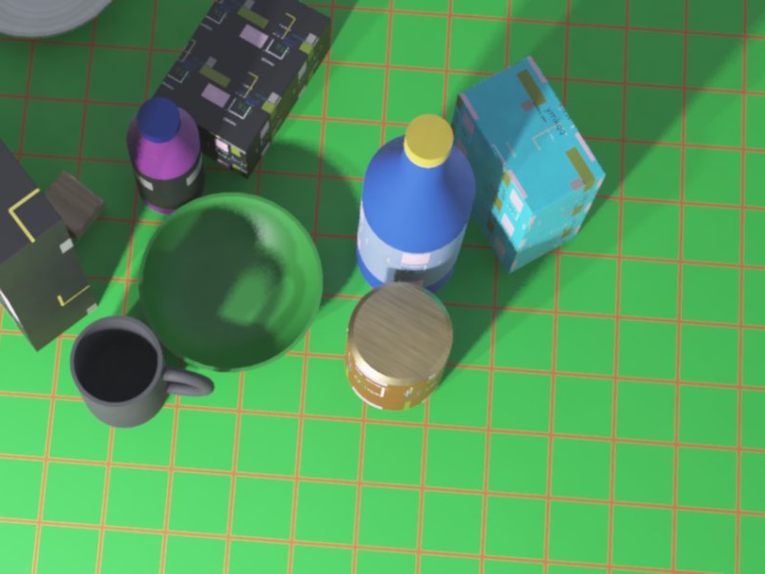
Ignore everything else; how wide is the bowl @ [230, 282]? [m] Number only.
0.14
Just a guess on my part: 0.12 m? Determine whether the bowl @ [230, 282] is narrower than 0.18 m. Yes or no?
Yes.
